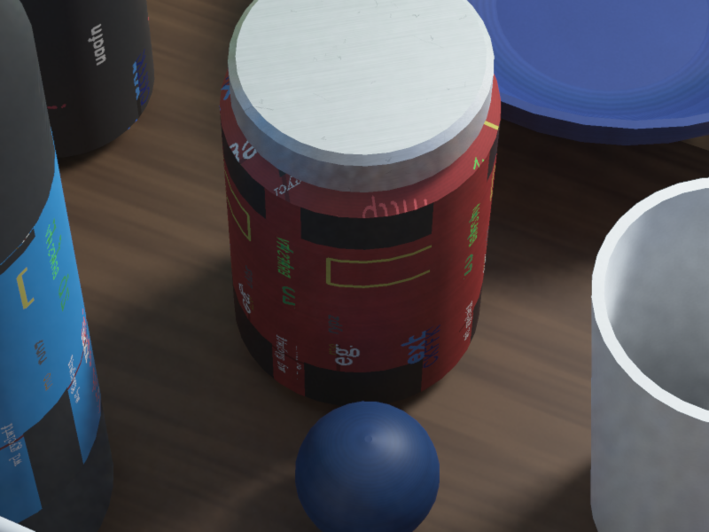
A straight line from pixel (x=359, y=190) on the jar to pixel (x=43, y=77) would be 5.5 in long.
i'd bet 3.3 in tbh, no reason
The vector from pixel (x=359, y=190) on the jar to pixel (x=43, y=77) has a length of 5.5 in.
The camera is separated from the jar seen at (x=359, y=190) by 20.5 in.
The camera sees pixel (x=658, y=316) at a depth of 22 in.
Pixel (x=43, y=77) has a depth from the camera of 24.4 in.
